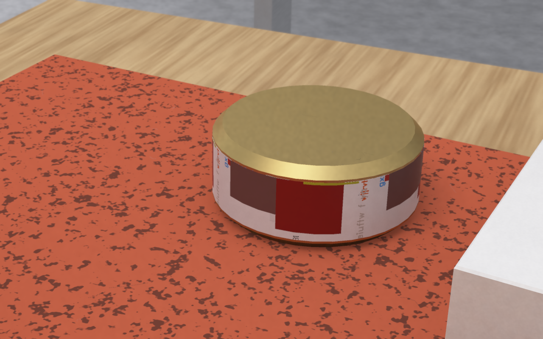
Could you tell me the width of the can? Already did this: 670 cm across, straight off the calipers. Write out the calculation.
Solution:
670 cm can't be right, so I'll go by the picture.
Distance ≈ 39.1 cm
Edge pixels: (212, 166), (421, 166)
Span in pixels = 421 - 212 = 209 px
Focal length ≈ 1000 px
Physical span = distance * span in pixels / focal length = 39.1 * 209 / 1000 = 8.2 cm
